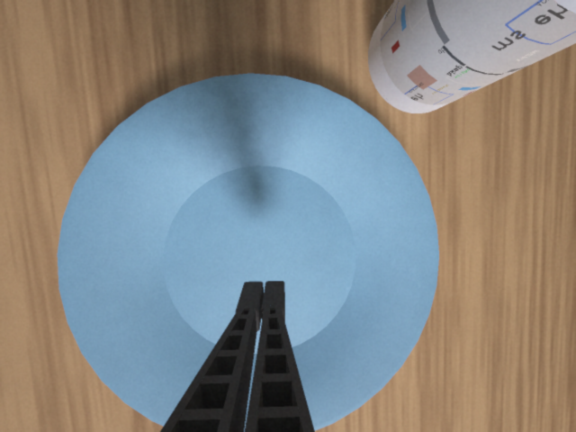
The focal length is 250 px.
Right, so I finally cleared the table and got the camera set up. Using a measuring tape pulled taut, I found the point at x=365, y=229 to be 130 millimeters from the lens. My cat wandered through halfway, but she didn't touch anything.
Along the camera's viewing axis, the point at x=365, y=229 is 130 millimeters out.
